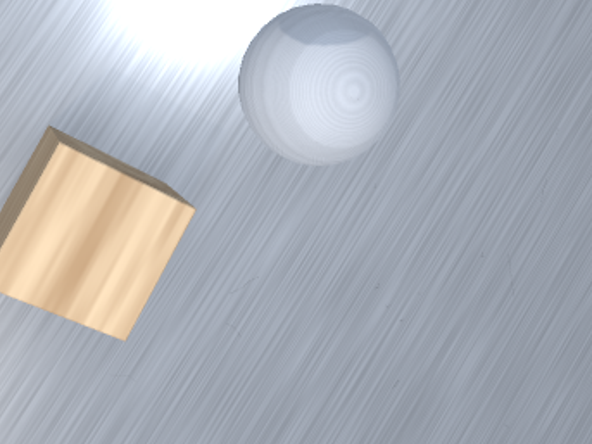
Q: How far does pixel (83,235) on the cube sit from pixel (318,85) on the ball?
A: About 8.5 cm
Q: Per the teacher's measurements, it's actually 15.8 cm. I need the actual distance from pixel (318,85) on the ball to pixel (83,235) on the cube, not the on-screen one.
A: 15.8 cm
